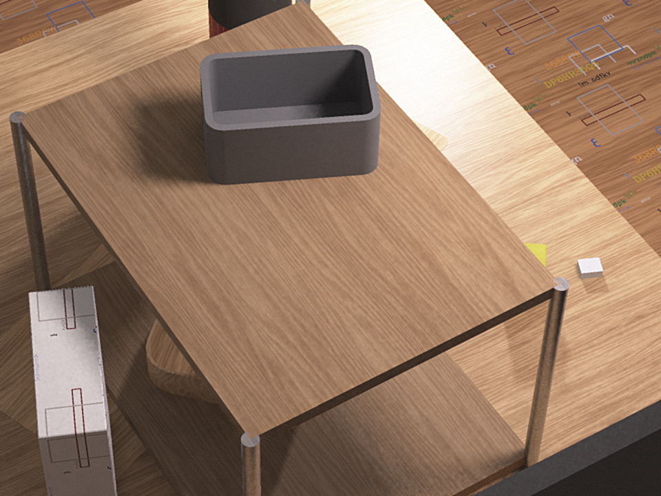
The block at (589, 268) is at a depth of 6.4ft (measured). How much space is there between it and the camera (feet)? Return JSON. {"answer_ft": 6.4}
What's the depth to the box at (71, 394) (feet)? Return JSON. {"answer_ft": 5.2}
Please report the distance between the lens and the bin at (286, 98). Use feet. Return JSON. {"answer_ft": 5.7}
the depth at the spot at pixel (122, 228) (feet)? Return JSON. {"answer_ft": 5.4}
